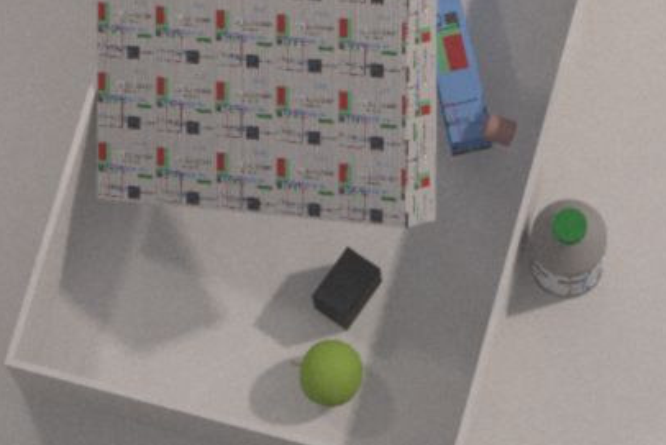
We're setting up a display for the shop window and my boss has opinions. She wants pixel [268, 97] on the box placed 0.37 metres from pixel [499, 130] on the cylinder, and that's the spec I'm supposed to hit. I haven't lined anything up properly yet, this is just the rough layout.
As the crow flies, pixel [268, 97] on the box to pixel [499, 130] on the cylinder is 0.24 metres.
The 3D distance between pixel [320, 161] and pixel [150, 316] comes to 0.27 metres.
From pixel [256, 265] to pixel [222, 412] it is 0.14 metres.
